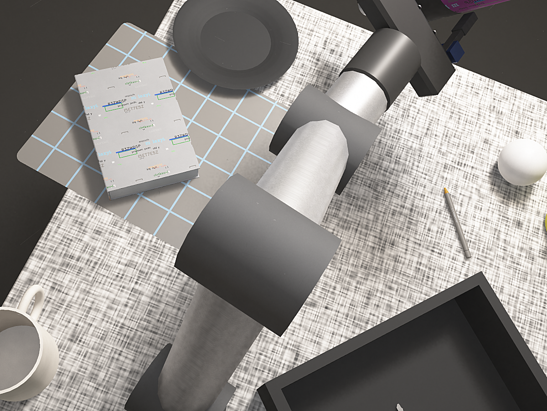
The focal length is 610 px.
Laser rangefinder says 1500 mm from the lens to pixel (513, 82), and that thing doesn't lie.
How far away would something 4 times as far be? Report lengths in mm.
6000
